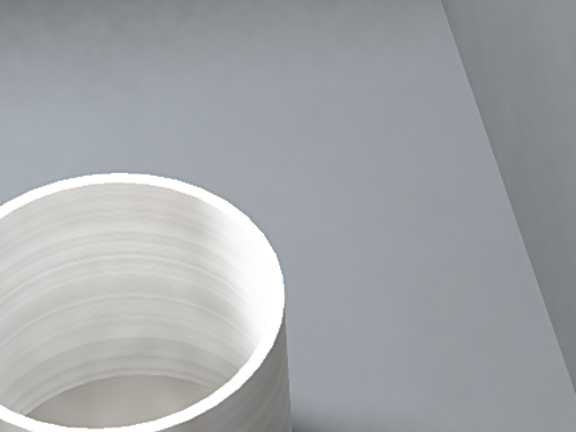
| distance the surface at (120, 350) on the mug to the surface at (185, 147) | 9.8 cm |
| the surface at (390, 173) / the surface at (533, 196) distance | 6.3 cm |
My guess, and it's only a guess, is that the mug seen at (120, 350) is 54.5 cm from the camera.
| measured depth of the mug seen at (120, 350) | 79.8 cm |
